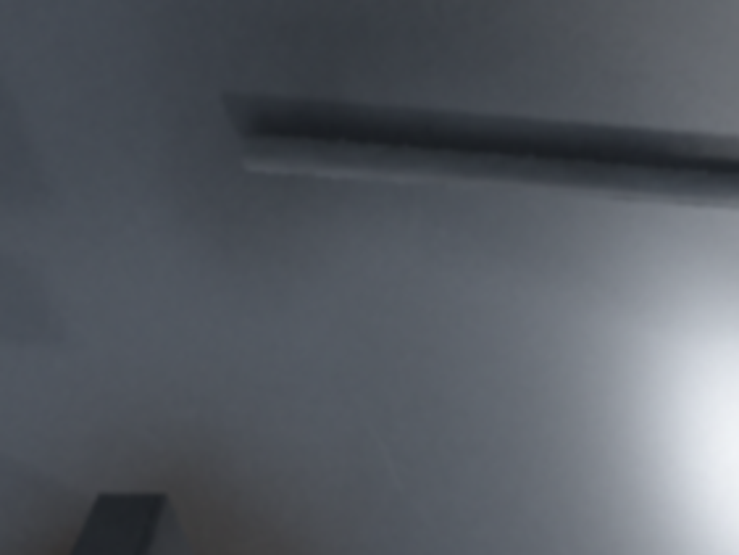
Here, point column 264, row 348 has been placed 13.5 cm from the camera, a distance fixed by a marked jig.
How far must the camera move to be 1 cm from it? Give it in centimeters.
12.5
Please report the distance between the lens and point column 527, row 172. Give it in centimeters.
10.6
